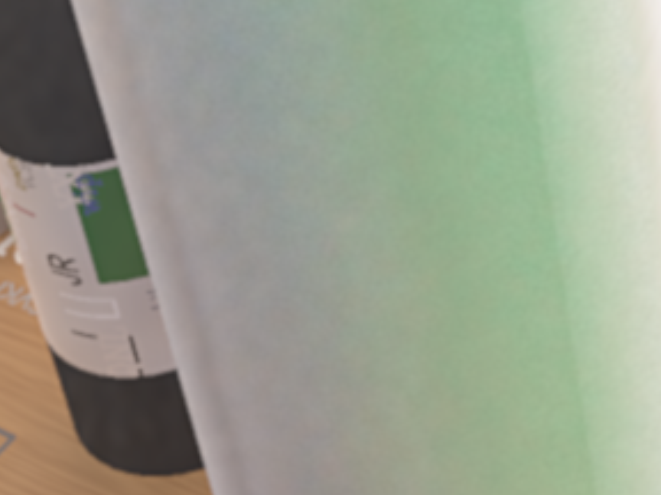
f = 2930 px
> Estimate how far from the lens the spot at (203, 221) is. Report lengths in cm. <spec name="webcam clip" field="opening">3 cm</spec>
38 cm
